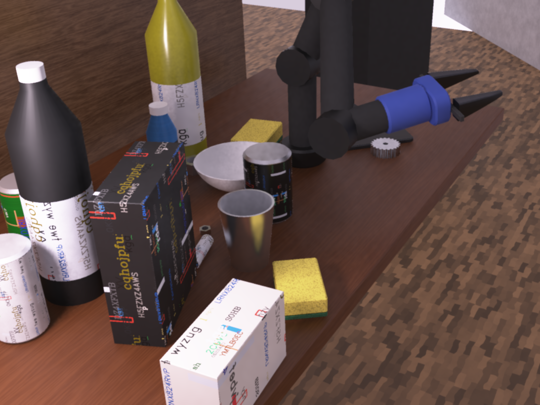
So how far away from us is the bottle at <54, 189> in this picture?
829 millimeters

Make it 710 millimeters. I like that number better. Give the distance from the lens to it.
829 millimeters

